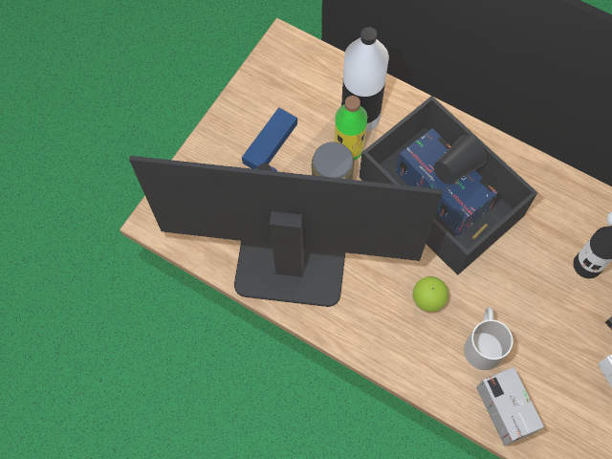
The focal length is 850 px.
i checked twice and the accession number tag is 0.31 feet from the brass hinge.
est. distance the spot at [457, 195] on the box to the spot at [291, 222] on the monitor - 1.3 feet
